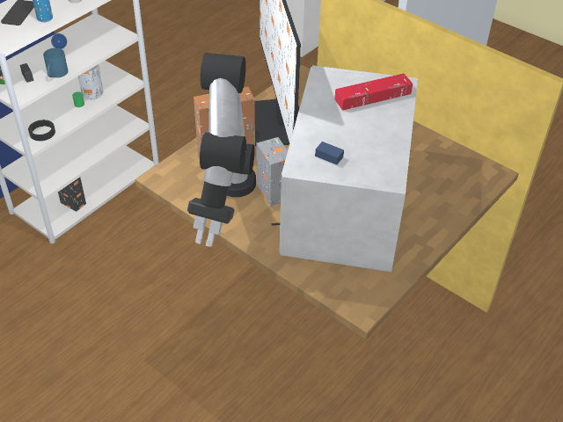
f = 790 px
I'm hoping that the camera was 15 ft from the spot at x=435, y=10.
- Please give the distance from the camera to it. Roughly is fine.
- 11 ft
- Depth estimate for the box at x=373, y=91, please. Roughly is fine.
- 7 ft
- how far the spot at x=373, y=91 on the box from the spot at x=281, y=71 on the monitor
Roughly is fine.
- 1 ft
